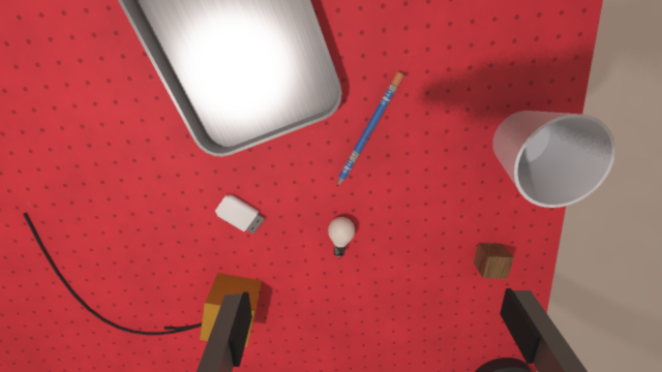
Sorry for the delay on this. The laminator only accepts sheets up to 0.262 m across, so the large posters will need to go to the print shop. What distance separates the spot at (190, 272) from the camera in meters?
0.461 m.
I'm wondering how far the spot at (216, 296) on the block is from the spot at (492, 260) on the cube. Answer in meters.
0.321 m.
